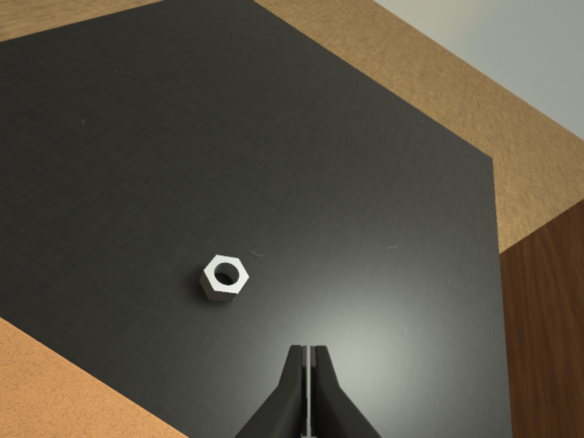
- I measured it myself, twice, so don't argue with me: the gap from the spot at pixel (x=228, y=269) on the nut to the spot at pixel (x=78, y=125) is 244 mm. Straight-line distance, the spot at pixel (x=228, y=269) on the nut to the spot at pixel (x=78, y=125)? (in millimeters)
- 244 mm.
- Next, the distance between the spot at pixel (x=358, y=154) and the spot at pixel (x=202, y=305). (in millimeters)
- Roughly 395 mm.
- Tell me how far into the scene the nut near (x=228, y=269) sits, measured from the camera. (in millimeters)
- Roughly 367 mm.
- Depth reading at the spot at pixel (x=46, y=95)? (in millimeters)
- Roughly 420 mm.
